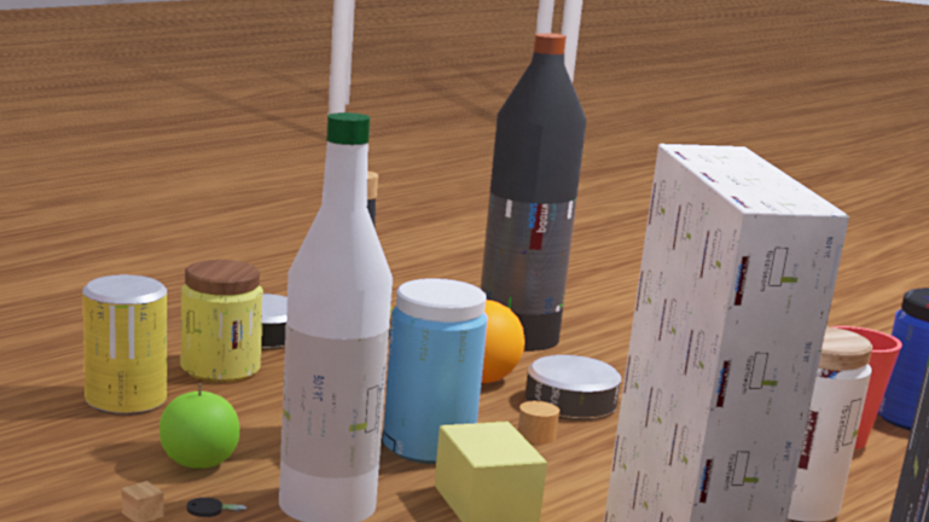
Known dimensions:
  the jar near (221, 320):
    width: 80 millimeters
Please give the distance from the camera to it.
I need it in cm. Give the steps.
Actual size ~ 8.0 cm (given)
Edges: (181, 321), (261, 321)
Size in the image = 261 - 181 = 80 px
Focal length ~ 1370 px
Depth = focal length * actual size / size in the image = 1370 * 8.0 / 80 = 137.0 cm
